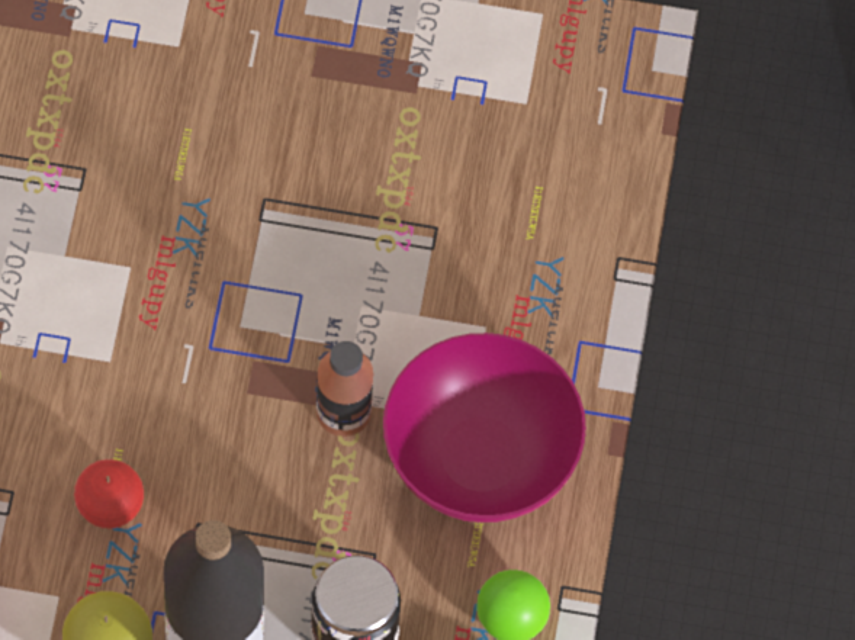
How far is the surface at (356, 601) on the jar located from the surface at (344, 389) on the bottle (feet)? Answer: 0.7 ft
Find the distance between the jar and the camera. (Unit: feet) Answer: 14.4 ft
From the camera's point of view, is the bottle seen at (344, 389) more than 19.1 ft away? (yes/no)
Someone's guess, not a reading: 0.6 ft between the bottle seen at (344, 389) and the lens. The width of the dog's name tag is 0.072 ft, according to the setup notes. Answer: No
